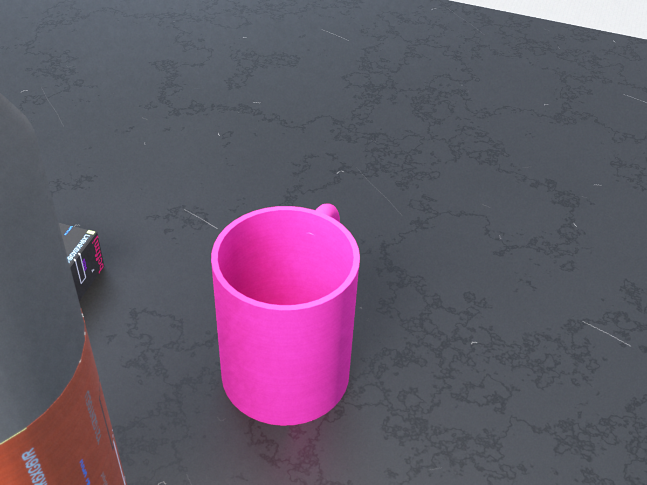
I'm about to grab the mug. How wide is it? 0.069 m
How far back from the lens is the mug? 0.387 m
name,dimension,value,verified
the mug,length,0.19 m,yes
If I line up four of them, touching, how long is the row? 0.76 m
